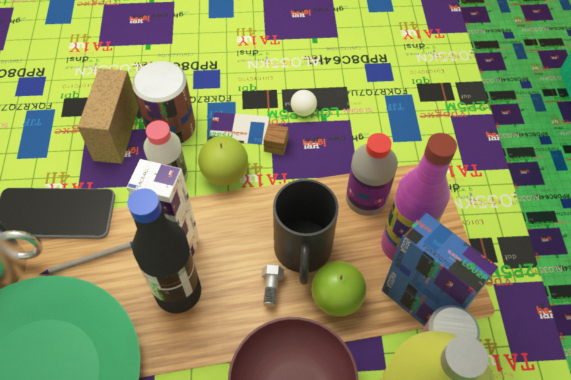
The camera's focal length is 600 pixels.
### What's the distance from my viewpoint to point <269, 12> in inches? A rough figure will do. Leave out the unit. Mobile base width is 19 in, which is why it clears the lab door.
41

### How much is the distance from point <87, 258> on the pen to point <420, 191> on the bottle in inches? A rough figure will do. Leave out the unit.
17

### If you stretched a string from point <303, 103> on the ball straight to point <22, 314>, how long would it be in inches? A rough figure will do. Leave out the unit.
19

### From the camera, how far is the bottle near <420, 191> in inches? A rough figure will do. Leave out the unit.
26

